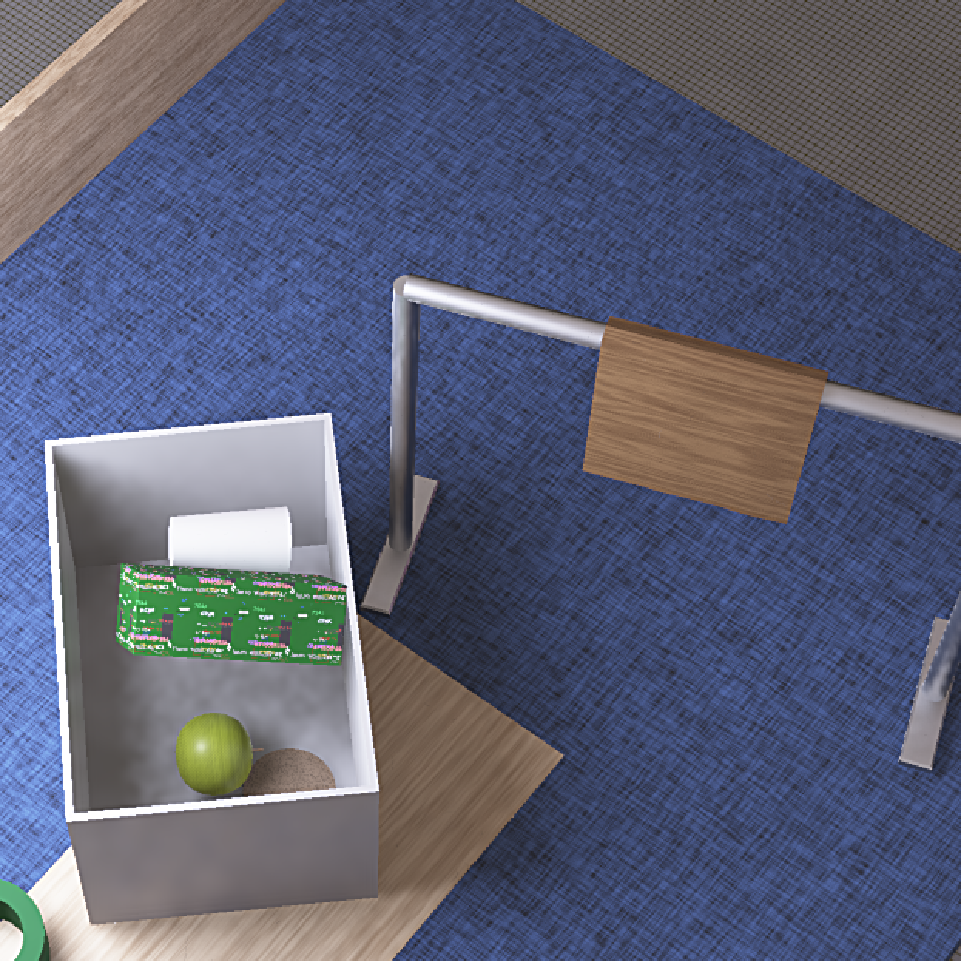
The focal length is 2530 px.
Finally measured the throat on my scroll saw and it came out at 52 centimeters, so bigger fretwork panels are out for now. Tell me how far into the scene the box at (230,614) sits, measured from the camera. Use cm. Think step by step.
Physical span ≈ 19.4 cm
Edges: (119, 608), (342, 622)
Apparent span = √((342 − 119)² + (622 − 608)²) = 223 px
Distance = focal length × physical span ÷ apparent span = 2530 × 19.4 ÷ 223 = 220.1 cm
